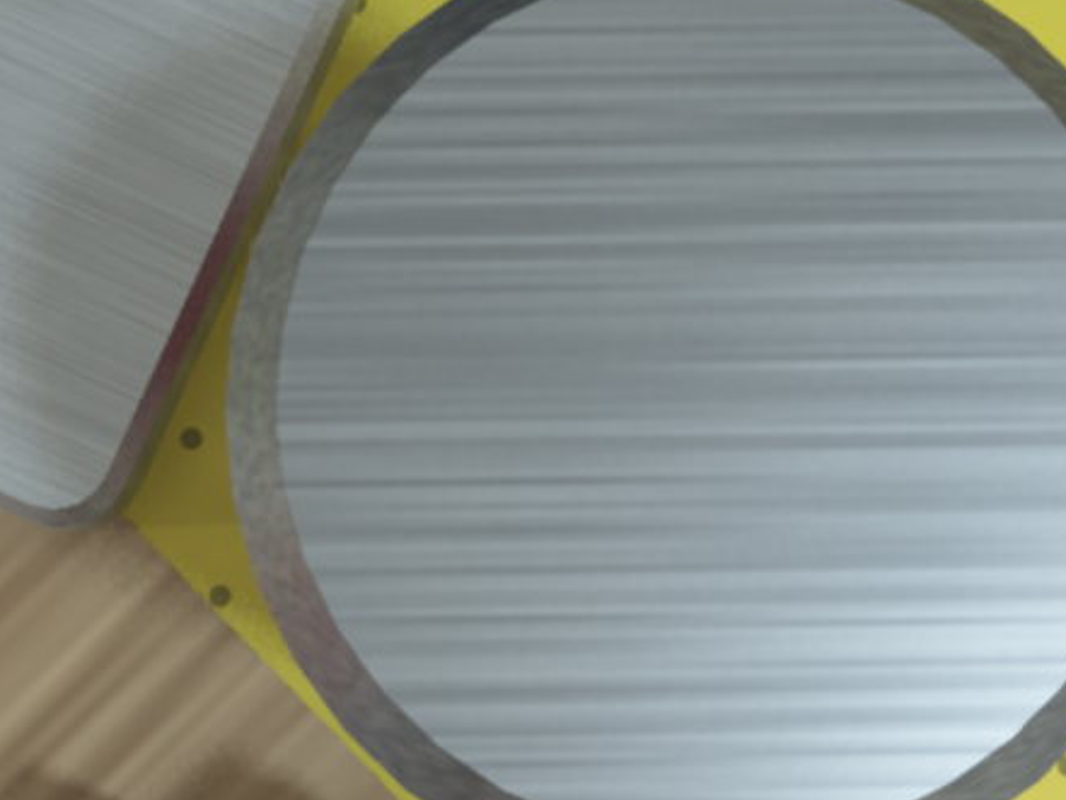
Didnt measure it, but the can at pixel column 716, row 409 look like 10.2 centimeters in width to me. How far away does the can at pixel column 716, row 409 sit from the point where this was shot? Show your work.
Physical size ≈ 6.5 cm
Endpoints: (371, 64), (1063, 756)
Size in pixels = √((1063 - 371)² + (756 - 64)²) = 979 px
Focal length ≈ 2260 px
Depth = focal length × physical size / size in pixels = 2260 × 6.5 / 979 = 15.0 cm
